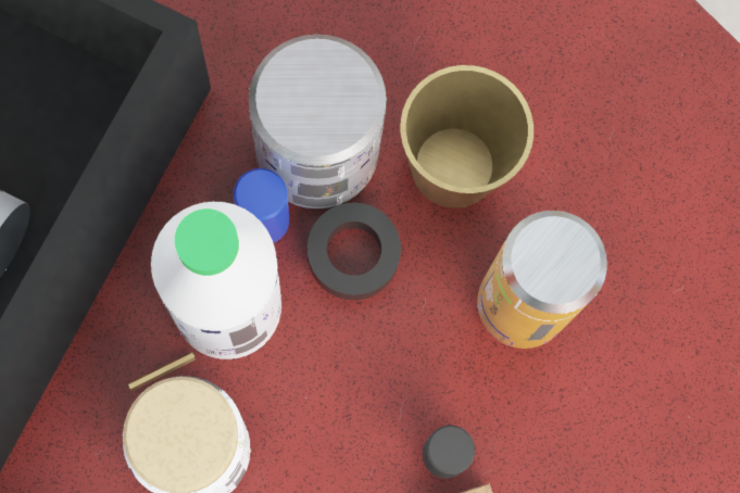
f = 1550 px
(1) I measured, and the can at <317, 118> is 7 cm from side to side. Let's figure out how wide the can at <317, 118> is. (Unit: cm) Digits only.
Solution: 7
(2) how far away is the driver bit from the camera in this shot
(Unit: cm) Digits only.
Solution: 88.7
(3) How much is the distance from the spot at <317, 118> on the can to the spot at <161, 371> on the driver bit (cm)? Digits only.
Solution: 18.3
